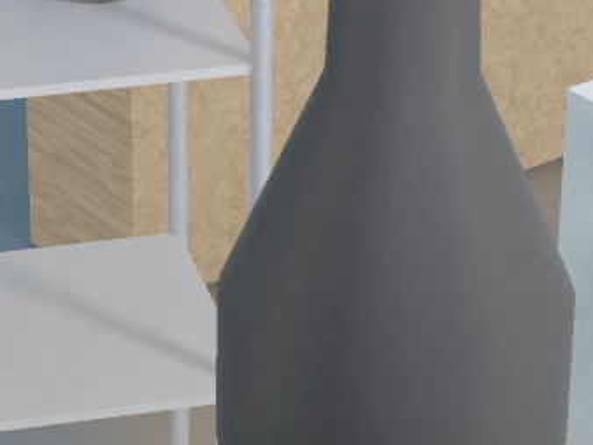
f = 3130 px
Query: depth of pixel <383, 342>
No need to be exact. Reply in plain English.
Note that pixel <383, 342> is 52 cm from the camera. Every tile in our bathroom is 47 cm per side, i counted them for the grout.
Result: The depth is 52 cm.
